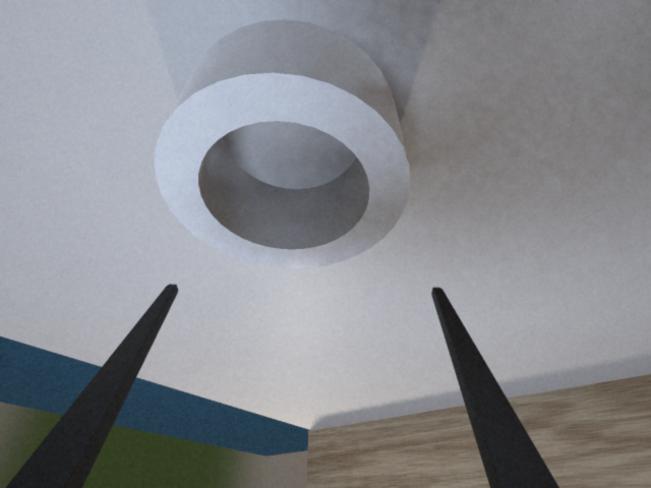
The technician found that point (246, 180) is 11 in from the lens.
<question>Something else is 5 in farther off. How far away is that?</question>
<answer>Going by the figure you gave, it's 16 in.</answer>
